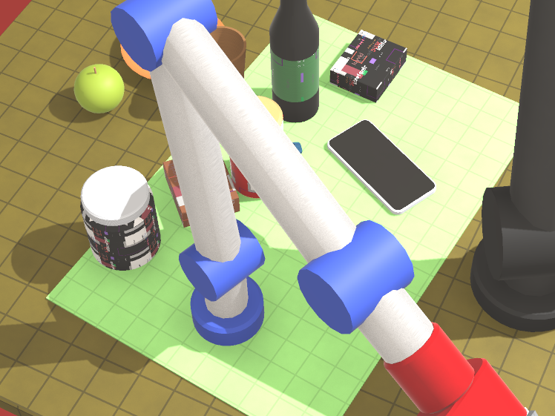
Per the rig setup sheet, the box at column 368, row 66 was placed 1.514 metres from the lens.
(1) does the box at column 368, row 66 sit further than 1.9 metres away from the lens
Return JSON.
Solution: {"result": false}
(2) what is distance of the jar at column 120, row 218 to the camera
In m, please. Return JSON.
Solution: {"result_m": 1.288}
